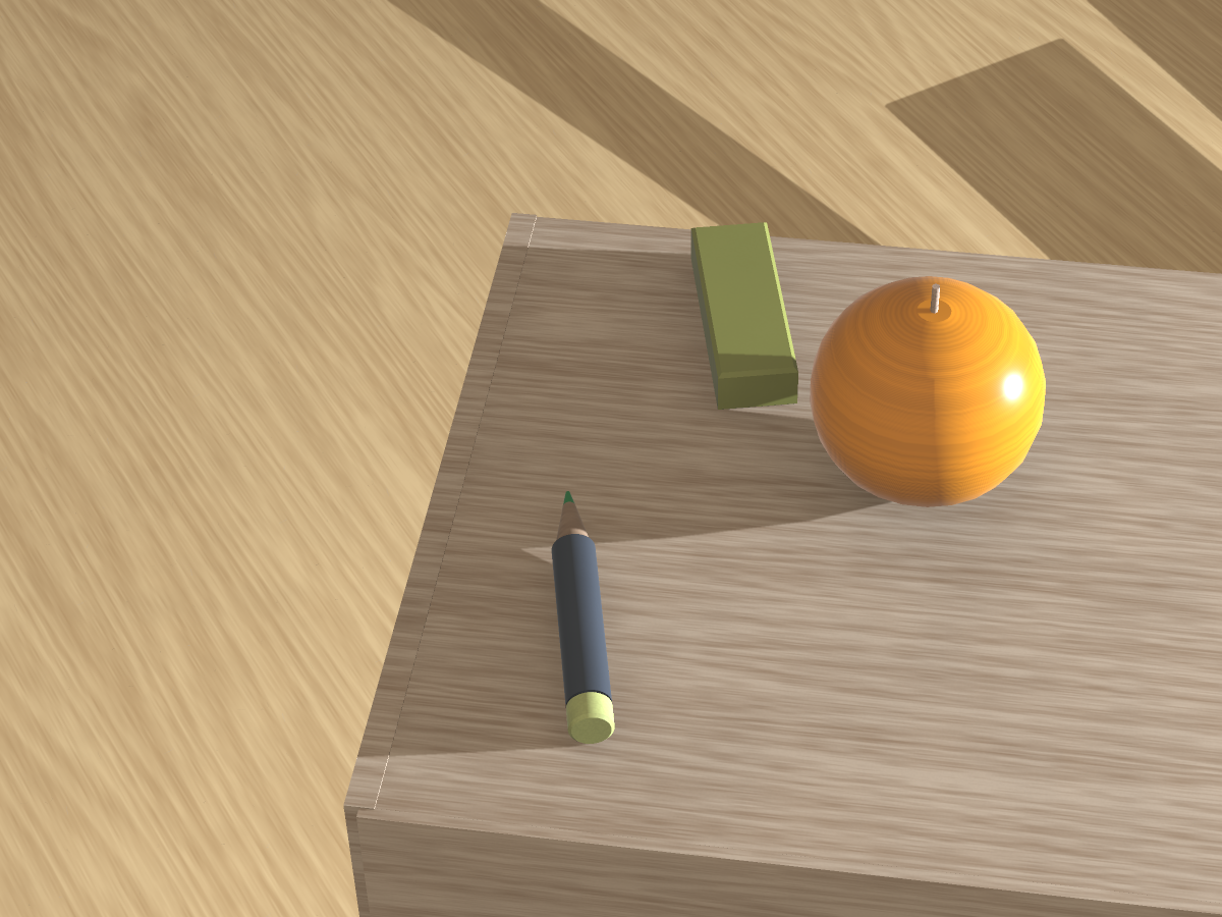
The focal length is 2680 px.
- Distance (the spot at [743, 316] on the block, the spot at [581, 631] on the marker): 155 millimeters
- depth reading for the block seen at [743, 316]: 940 millimeters
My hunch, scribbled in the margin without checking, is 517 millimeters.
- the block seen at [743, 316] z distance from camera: 940 millimeters
